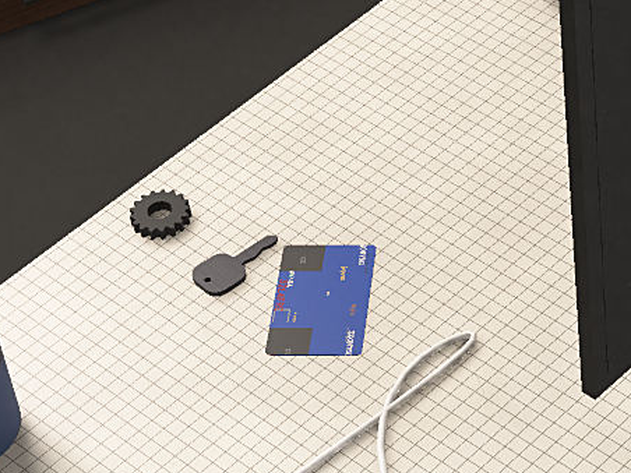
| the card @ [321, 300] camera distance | 1.36m |
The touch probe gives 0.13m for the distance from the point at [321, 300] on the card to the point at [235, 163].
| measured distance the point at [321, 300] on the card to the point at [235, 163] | 0.13m |
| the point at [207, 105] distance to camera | 2.83m |
